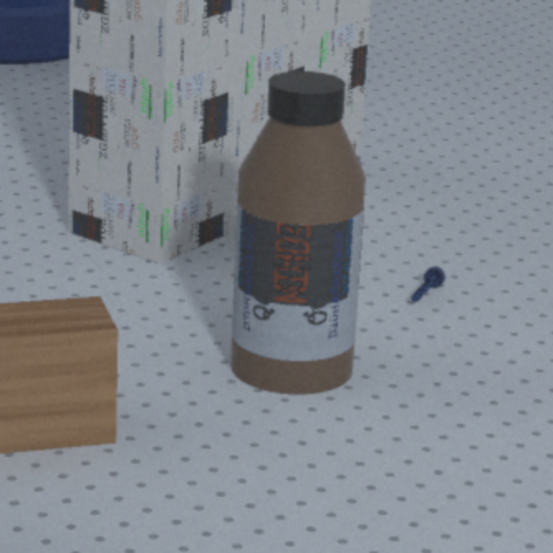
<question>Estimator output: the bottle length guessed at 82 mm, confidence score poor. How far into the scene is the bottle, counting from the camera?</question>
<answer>769 mm.</answer>
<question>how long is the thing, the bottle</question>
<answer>128 mm.</answer>
